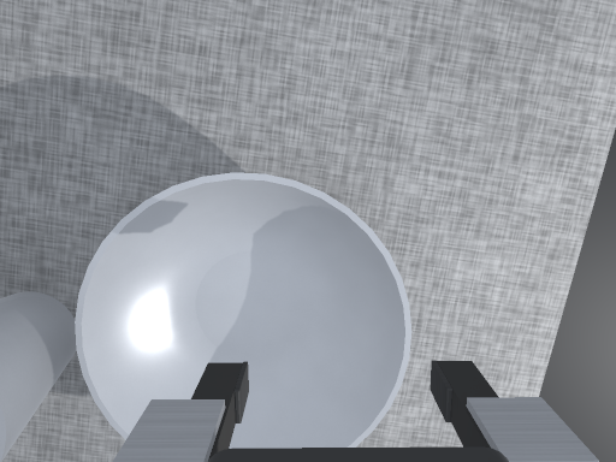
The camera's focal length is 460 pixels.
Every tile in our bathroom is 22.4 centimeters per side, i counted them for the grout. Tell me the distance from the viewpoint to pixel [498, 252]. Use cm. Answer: 26.4
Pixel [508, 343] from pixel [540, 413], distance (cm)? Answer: 15
